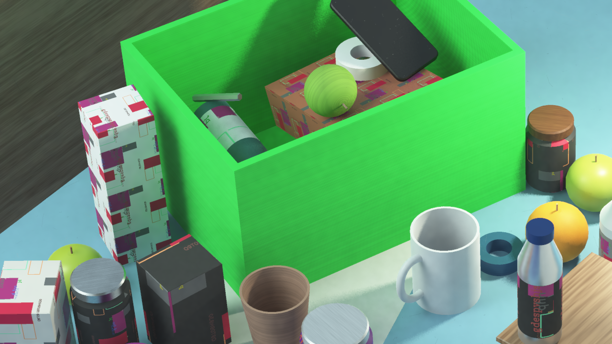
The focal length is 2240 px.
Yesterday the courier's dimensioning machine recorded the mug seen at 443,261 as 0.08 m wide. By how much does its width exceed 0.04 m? That comes to 0.04 m.
